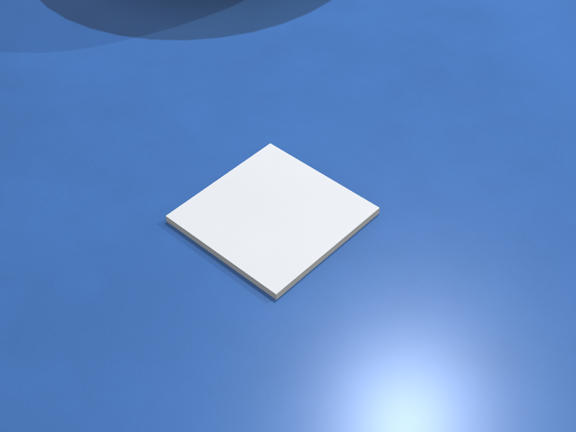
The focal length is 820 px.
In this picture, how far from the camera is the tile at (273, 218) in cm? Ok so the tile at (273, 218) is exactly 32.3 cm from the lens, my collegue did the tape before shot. 32.3 cm
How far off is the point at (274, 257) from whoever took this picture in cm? 30.8 cm
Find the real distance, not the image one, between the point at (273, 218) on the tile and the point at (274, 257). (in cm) 2.1 cm
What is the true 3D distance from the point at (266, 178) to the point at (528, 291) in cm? 11.4 cm
